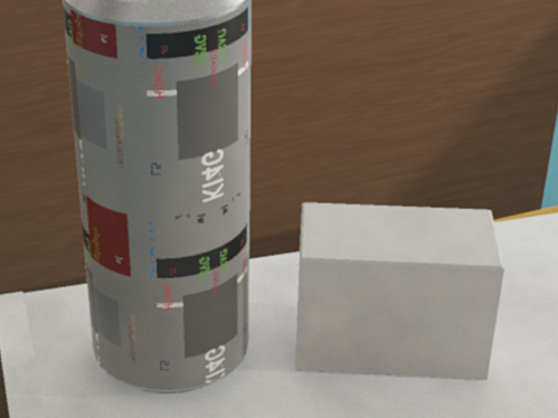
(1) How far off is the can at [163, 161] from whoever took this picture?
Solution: Along the camera's viewing axis, the can at [163, 161] is 311 mm out.
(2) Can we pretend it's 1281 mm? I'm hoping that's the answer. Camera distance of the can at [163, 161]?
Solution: The range from the camera to the can at [163, 161] is 311 mm.
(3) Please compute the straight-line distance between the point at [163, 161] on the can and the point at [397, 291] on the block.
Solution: The direct distance between the point at [163, 161] on the can and the point at [397, 291] on the block works out to 90 mm.
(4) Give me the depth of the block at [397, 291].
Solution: In camera coordinates, the block at [397, 291] has a depth of 352 mm.
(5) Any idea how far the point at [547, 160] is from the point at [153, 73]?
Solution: The distance from the point at [547, 160] to the point at [153, 73] is 1266 mm.
